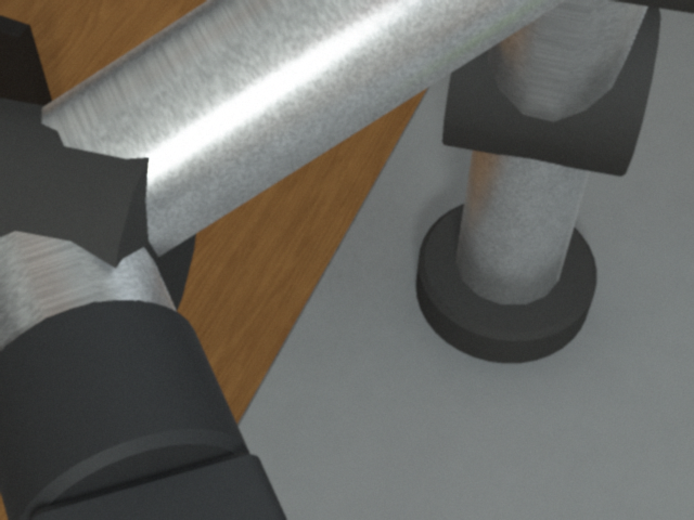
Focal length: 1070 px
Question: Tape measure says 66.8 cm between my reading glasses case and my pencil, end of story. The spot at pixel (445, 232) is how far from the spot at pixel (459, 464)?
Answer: About 15.6 cm, straight-line.

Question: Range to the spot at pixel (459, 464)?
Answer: I'd estimate 65 cm.

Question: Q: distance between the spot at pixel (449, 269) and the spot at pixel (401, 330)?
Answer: roughly 5.3 cm

